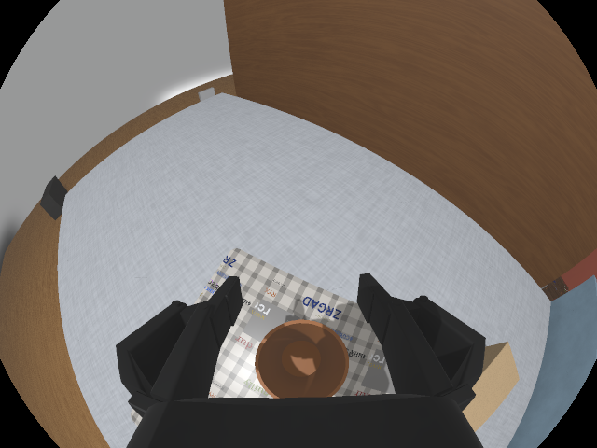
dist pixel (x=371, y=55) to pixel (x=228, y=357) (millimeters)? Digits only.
651

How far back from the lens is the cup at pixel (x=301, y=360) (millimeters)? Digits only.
214

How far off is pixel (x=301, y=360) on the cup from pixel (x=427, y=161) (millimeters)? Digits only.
513

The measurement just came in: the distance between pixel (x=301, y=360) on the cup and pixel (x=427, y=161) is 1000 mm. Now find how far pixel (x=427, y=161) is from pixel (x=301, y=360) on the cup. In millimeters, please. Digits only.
1000

